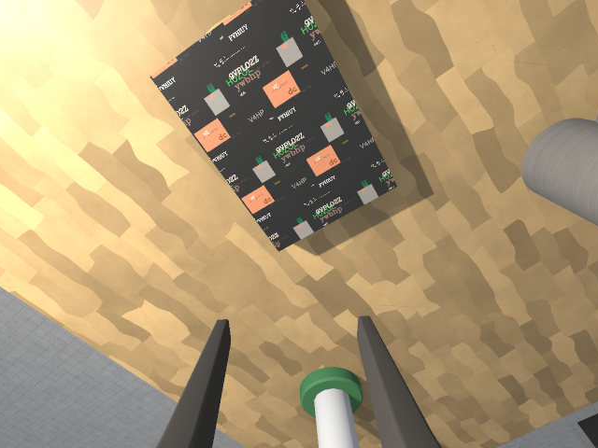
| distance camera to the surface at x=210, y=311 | 43.2 centimetres. |
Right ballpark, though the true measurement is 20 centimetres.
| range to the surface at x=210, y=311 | 20 centimetres. |
